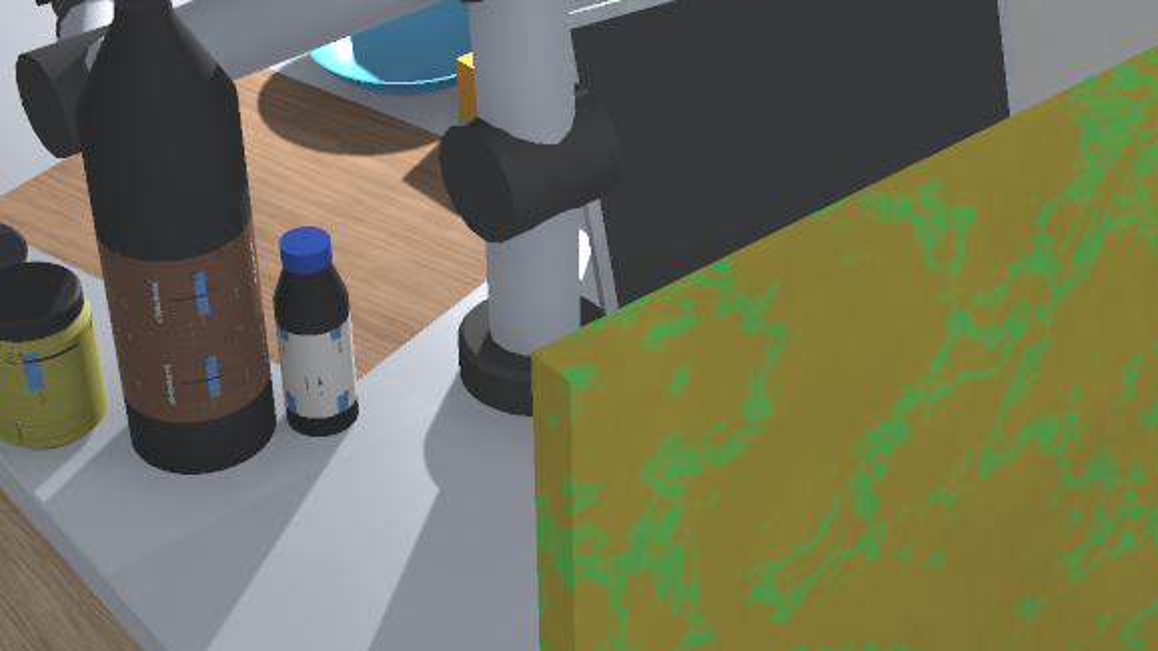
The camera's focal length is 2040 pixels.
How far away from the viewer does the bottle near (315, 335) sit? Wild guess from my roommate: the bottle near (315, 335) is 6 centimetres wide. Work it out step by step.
Actual span ≈ 4.3 cm
Opposite edges: (276, 335), (350, 327)
Span in the image = √((350 - 276)² + (335 - 327)²) = 74 px
Distance = focal length × actual span / span in the image = 2040 × 4.3 / 74 = 118.5 cm
